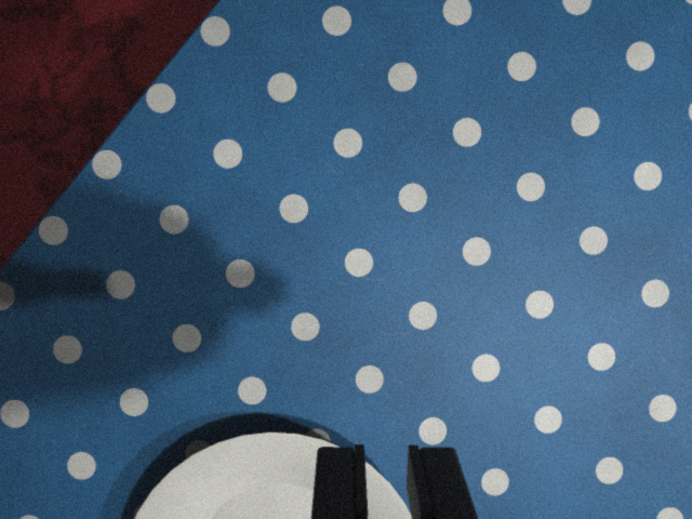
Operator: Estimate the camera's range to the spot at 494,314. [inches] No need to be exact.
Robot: 10 inches
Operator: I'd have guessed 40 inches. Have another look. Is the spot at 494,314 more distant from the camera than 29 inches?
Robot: no
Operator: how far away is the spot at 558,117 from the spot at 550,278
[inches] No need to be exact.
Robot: 3 inches
